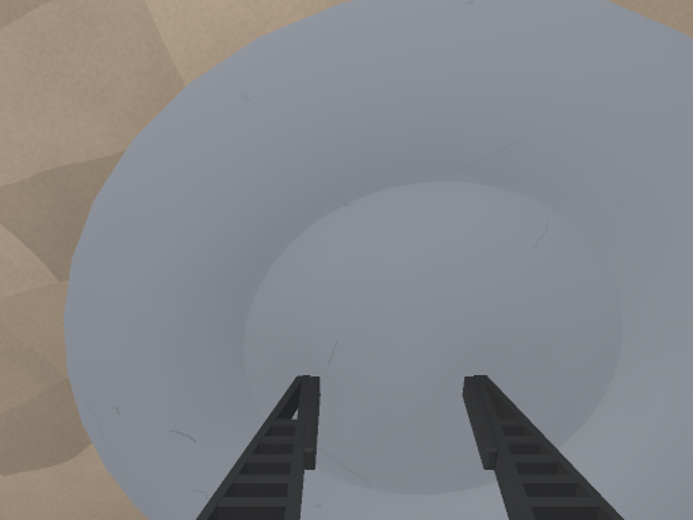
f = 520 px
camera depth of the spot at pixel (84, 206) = 0.112m
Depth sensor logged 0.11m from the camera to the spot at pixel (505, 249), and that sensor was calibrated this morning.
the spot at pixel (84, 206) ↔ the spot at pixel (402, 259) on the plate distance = 0.069m
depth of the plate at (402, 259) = 0.111m
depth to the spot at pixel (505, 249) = 0.11m
